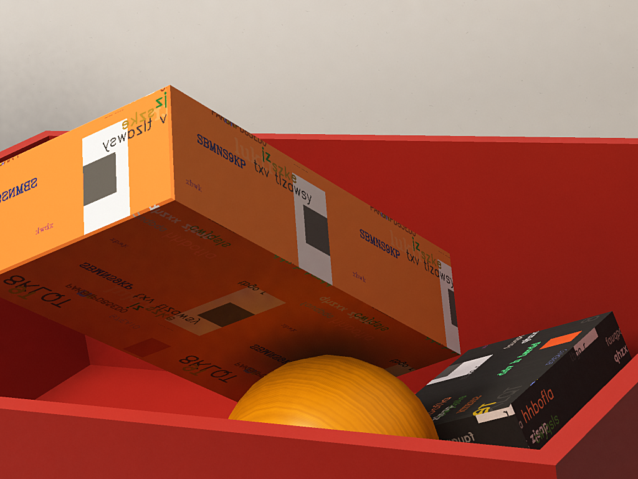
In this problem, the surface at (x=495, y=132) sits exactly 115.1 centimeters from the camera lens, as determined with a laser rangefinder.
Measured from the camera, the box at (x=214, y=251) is 53.6 centimeters away.
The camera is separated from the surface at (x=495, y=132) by 115.1 centimeters.
